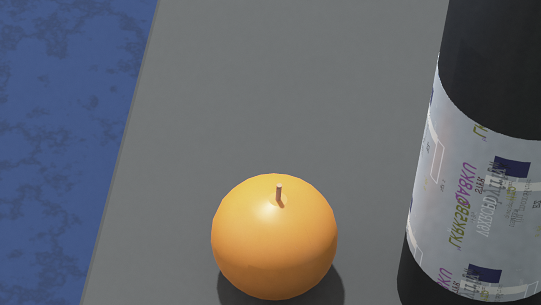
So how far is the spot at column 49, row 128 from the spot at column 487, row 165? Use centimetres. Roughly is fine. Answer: 105
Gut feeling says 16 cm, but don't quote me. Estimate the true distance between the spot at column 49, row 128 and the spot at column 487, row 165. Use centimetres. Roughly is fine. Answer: 105
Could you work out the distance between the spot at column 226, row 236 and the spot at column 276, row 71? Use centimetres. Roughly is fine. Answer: 16
